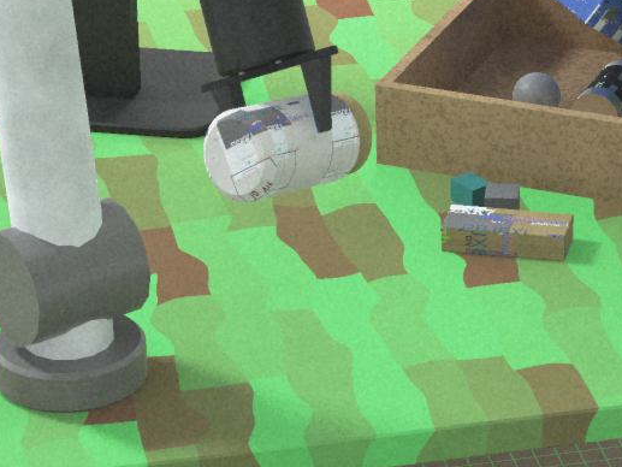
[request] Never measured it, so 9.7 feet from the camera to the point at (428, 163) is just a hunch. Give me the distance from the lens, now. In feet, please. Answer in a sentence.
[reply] The point at (428, 163) sits about 11.2 feet away.
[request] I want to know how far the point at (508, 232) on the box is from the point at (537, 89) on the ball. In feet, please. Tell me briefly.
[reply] Around 0.8 feet.
